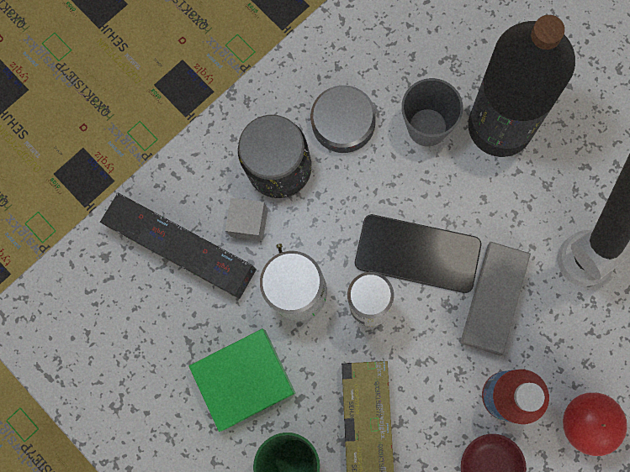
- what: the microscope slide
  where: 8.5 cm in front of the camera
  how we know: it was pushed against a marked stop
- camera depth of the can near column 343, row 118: 110.1 cm
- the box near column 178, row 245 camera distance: 107.8 cm
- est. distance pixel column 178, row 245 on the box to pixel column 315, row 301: 20.2 cm
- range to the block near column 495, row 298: 105.4 cm
